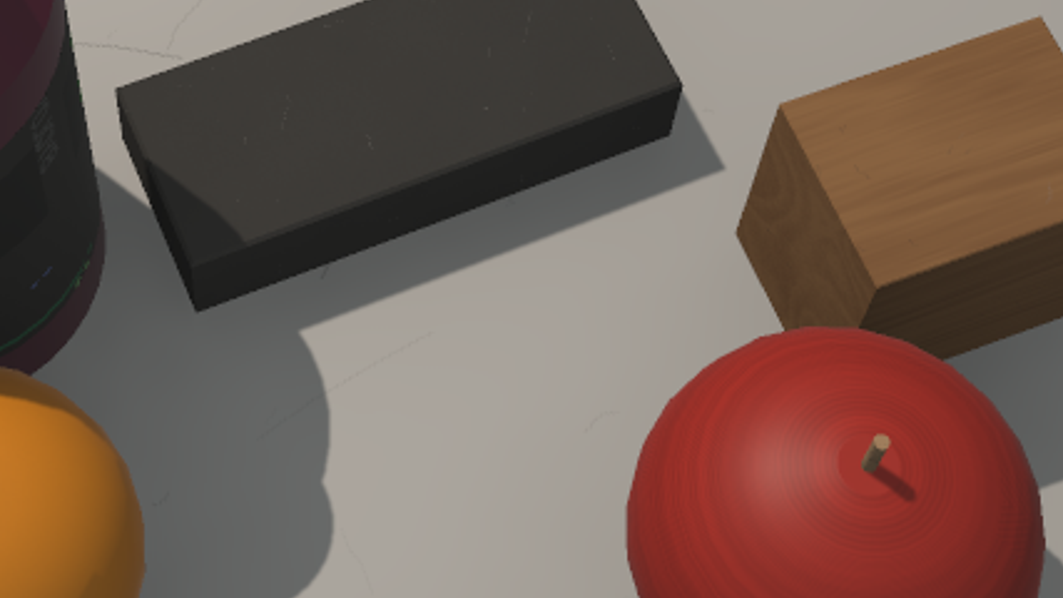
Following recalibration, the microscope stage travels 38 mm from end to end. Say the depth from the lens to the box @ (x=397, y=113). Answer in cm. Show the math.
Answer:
Actual size ≈ 10.3 cm
Edge pixels: (149, 203), (644, 17)
Size in pixels = √((644 − 149)² + (203 − 17)²) = 529 px
Focal length ≈ 2420 px
Distance = focal length × actual size ÷ size in pixels = 2420 × 10.3 ÷ 529 = 47.1 cm
